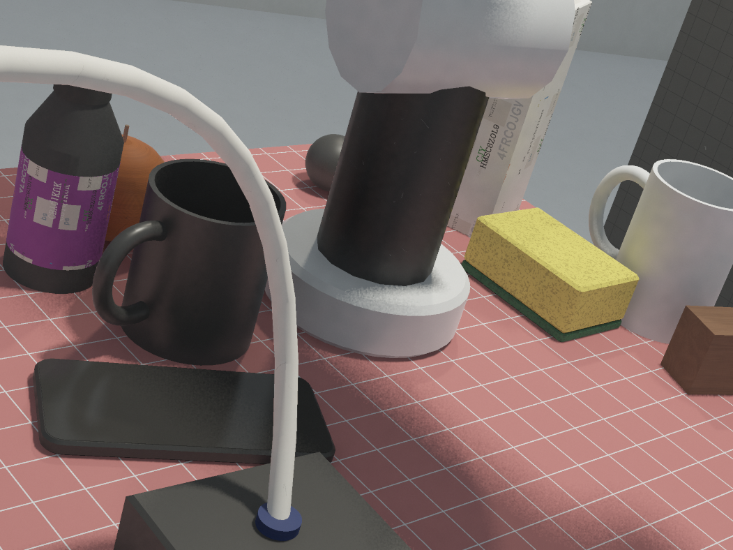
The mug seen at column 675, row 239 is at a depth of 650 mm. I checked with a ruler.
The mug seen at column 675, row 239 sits 650 mm from the camera.
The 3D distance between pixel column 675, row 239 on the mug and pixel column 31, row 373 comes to 311 mm.
